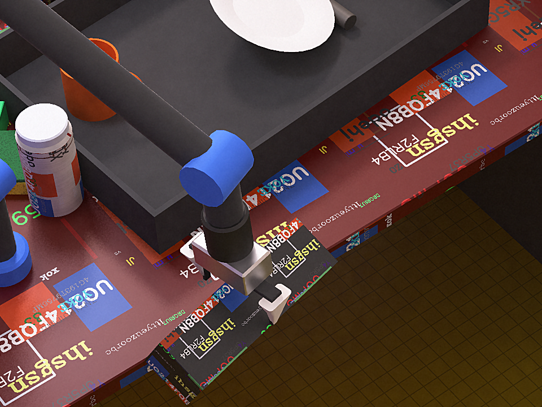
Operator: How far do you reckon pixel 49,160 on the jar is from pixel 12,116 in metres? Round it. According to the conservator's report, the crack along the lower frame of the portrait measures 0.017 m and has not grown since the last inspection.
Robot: It comes to 0.2 m.
